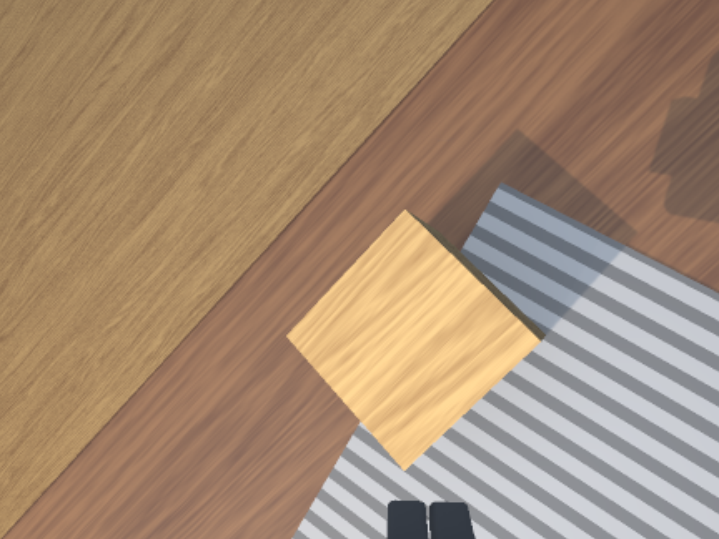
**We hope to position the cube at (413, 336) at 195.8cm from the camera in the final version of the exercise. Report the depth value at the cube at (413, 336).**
18.2cm

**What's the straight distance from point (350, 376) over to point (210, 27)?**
95.3cm

